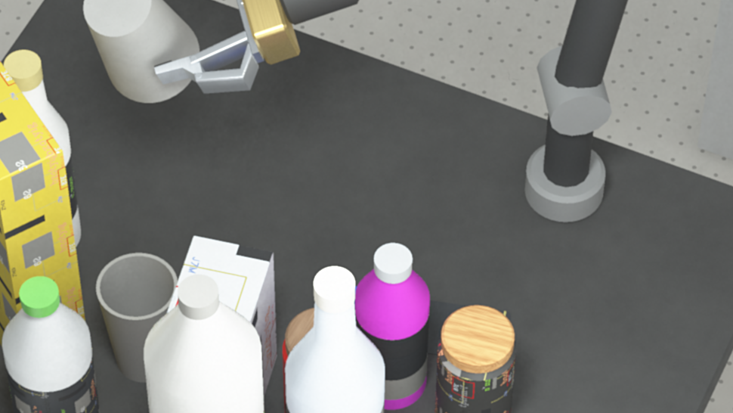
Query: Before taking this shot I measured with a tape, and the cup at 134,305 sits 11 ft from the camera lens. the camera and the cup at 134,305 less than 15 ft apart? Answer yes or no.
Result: Yes.
